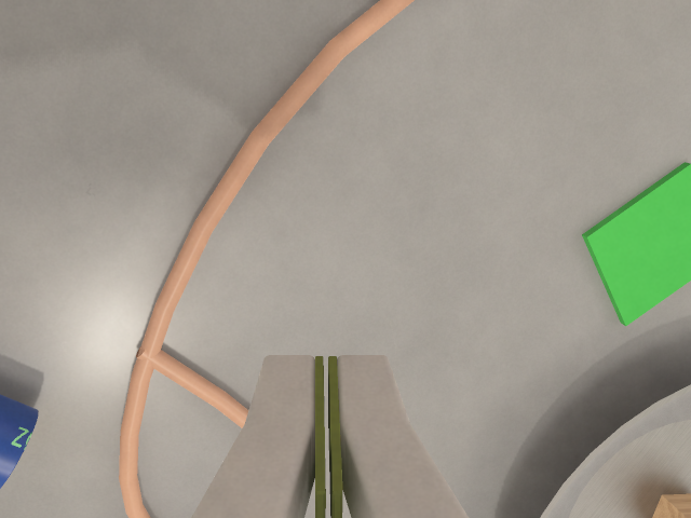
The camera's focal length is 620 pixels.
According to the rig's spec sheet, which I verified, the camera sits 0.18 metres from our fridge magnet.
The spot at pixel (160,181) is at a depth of 0.181 metres.
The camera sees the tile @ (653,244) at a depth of 0.243 metres.
